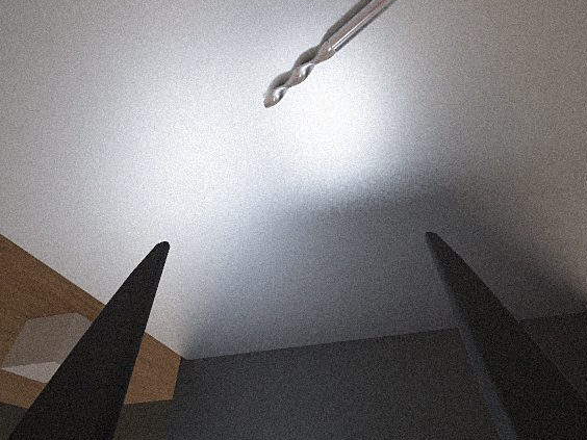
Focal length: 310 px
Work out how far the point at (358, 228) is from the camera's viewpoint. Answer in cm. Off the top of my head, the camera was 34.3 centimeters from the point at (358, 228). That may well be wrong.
approximately 29.2 centimeters
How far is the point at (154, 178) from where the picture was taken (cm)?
approximately 24 centimeters
